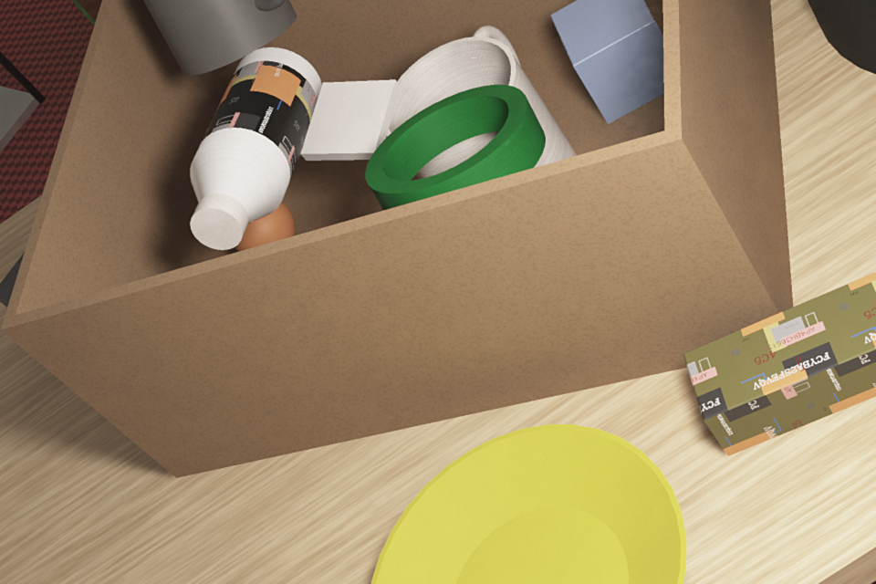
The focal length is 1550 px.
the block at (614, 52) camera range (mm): 939
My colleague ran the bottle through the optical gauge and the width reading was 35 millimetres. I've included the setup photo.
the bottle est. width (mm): 35
